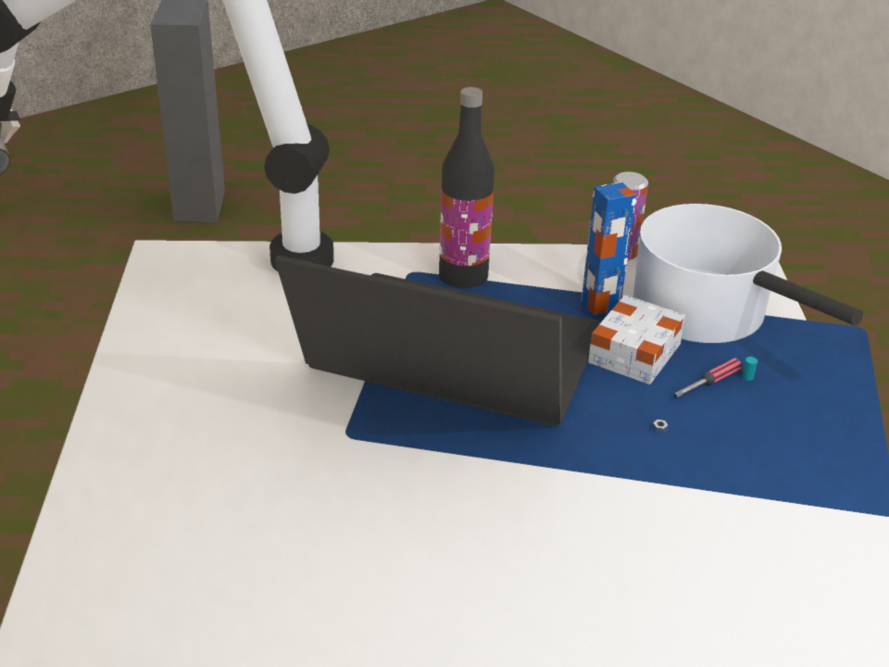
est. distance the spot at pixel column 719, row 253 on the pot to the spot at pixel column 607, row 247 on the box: 0.8 feet
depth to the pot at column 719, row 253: 6 feet
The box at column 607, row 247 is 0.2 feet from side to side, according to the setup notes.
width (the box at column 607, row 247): 0.2 feet
